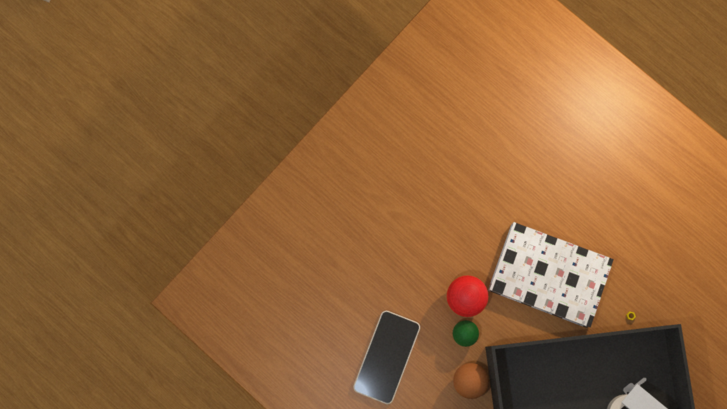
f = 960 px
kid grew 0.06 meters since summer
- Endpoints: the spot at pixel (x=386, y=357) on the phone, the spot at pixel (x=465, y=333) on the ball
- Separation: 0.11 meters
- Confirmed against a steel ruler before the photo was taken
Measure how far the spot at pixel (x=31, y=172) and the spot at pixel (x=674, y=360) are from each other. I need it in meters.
Approx. 1.24 meters

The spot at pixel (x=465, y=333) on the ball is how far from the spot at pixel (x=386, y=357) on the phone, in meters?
0.11 meters

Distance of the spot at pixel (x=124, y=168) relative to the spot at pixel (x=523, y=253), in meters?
Approx. 0.9 meters

